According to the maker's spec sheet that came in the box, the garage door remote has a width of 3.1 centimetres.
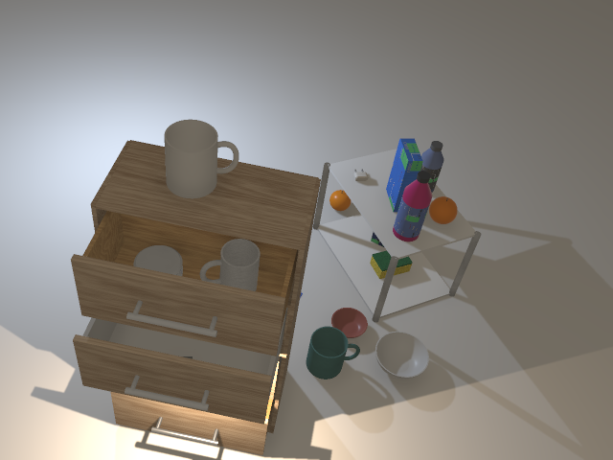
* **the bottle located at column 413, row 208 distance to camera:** 160.3 centimetres.
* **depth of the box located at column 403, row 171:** 166.1 centimetres.
